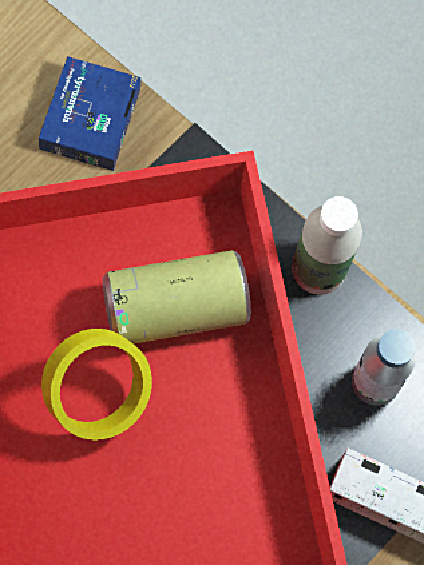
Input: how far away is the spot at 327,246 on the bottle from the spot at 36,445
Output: ~0.31 m
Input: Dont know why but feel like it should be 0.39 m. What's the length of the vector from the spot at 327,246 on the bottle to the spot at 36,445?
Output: ~0.31 m
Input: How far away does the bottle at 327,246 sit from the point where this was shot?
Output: ~1.5 m
